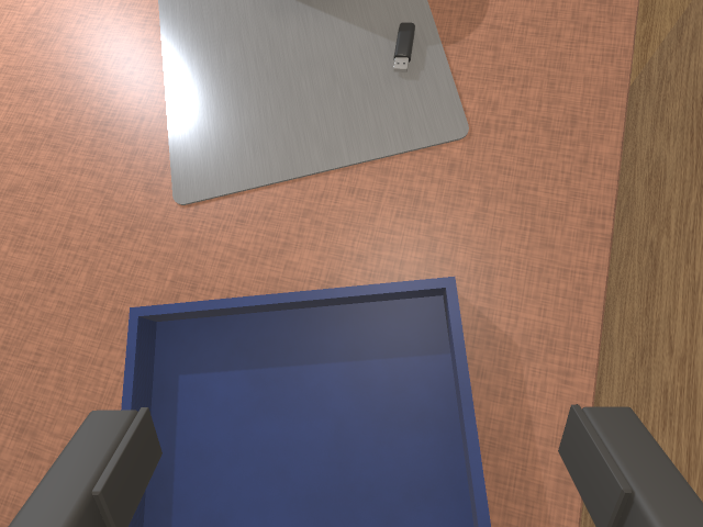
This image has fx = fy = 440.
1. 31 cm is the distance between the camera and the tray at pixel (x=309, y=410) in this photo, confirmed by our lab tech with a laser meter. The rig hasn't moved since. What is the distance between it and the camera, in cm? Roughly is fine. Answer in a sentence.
The answer is 31 cm.
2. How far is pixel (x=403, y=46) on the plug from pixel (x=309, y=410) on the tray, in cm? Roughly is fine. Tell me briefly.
31 cm
